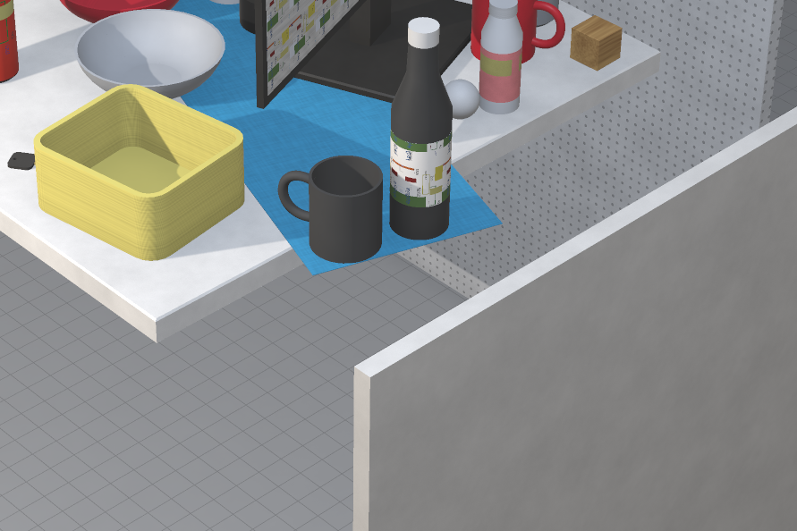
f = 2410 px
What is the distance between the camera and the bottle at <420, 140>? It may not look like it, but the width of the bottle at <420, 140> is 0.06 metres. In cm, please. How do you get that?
Real size = 6.0 cm (given)
Endpoints: (391, 128), (452, 129)
Size in the image = sqrt((452 - 391)**2 + (129 - 128)**2) = 61 px
Distance = focal length * real size / size in the image = 2410 * 6.0 / 61 = 237.0 cm
